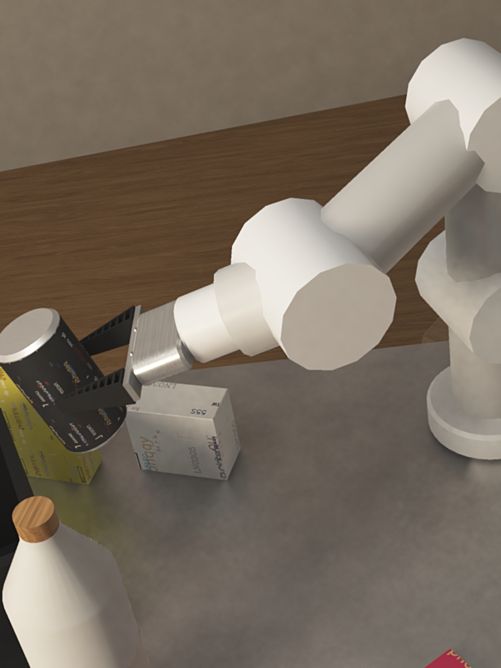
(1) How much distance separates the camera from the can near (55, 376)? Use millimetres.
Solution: 1002 millimetres.
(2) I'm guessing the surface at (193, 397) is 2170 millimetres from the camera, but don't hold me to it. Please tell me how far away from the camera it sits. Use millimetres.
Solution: 1243 millimetres.
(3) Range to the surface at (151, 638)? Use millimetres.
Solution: 1123 millimetres.
